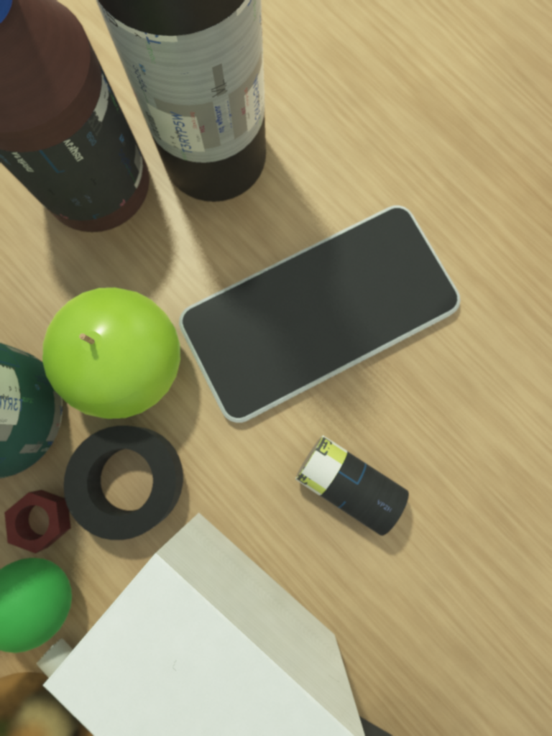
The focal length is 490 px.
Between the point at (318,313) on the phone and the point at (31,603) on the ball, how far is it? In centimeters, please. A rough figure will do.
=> Around 19 cm
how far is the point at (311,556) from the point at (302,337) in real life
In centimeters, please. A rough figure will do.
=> Around 11 cm
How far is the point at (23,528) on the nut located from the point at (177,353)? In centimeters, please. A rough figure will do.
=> Around 12 cm
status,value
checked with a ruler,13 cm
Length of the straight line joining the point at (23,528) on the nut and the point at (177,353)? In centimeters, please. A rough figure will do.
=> 13 cm
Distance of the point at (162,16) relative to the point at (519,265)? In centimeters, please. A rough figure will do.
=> Around 23 cm
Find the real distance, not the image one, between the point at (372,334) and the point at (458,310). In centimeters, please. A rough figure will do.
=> Around 6 cm
